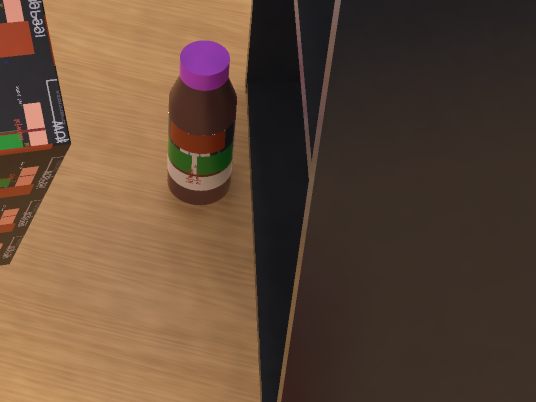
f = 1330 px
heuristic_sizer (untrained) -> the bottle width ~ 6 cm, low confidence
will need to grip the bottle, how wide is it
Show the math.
Depth ≈ 82.4 cm
Edge pixels: (168, 120), (234, 124)
Apparent size = √((234 - 168)² + (124 - 120)²) = 66 px
Real size = depth · apparent size / focal length = 82.4 · 66 / 1330 = 4.1 cm
